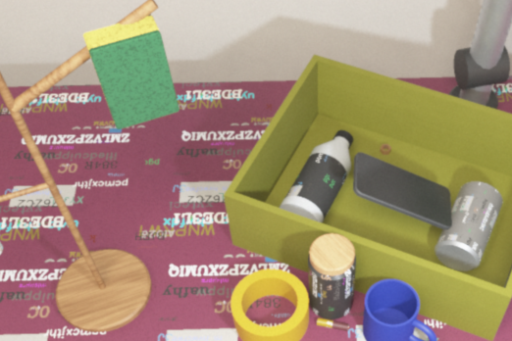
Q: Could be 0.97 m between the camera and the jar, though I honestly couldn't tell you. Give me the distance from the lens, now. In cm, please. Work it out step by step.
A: Actual span ≈ 5.8 cm
Edges: (309, 276), (354, 276)
Apparent span = 354 - 309 = 45 px
Focal length ≈ 730 px
Depth = focal length × actual span / apparent span = 730 × 5.8 / 45 = 94.1 cm
